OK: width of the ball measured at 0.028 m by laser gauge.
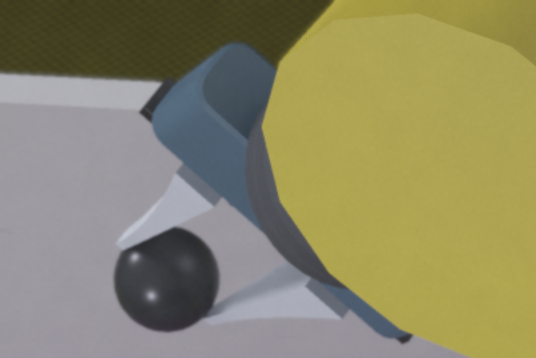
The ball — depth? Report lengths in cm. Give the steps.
Actual span ≈ 2.8 cm (given)
Edges: (120, 305), (216, 260)
Span in pixels = sqrt((216 - 120)^2 + (305 - 260)^2) = 106 px
Focal length ≈ 2180 px
Depth = focal length * actual span / span in pixels = 2180 * 2.8 / 106 = 57.6 cm
